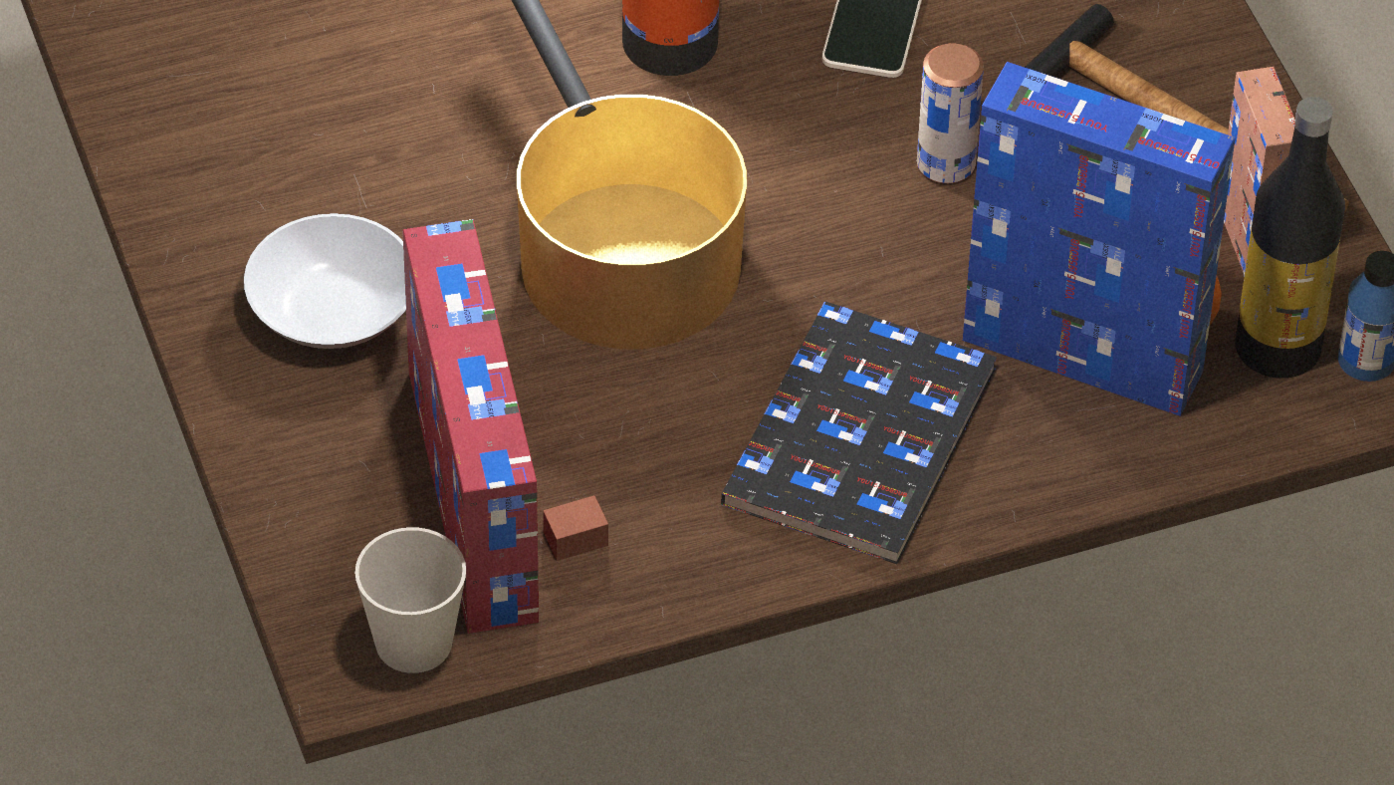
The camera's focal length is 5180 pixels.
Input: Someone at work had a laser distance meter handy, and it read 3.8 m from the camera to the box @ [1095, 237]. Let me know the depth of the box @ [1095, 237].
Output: 3.8 m, going by the figure you gave.
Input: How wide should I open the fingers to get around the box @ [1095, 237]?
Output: 0.19 m wide.
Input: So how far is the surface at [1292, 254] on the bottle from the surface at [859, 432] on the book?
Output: Straight line: 0.35 m.
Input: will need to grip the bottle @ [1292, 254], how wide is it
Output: 0.07 m wide.
